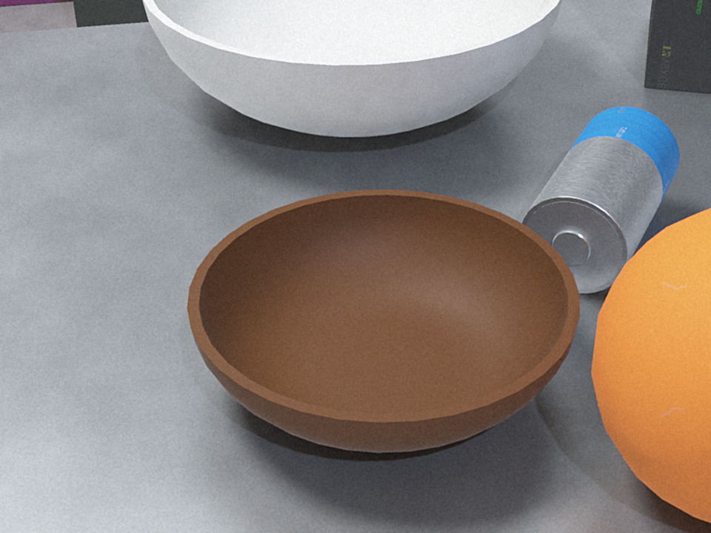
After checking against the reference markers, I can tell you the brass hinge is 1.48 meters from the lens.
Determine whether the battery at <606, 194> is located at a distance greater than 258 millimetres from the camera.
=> Yes
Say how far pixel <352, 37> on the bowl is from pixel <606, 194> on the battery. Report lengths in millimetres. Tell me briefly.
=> 185 millimetres
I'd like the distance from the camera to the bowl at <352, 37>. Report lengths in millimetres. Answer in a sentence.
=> It's roughly 514 millimetres from the lens.
